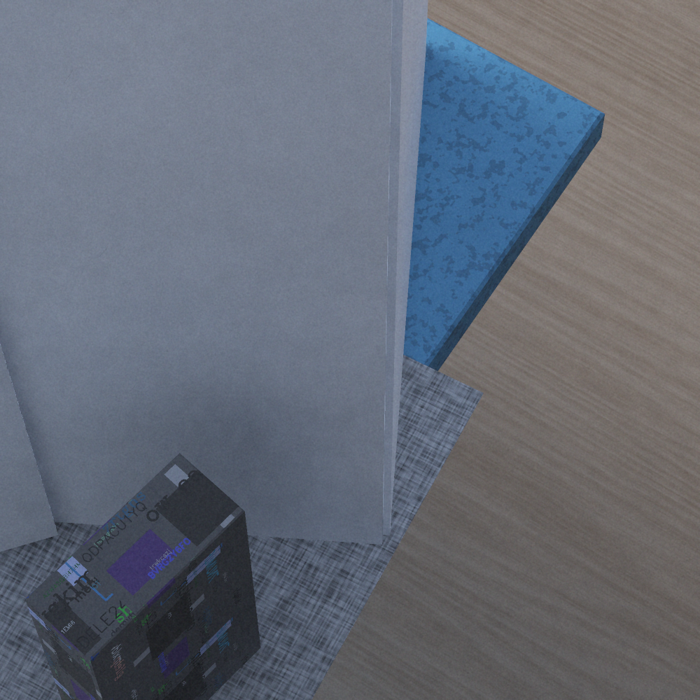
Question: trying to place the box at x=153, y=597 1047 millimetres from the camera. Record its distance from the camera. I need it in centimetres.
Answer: Approximately 104.5 cm.

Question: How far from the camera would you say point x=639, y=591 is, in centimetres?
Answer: Close to 189.1 cm.

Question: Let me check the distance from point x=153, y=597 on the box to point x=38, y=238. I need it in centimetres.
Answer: Roughly 16.8 cm in a straight line.

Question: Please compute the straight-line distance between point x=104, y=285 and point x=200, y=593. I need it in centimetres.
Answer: Approximately 15.9 cm.

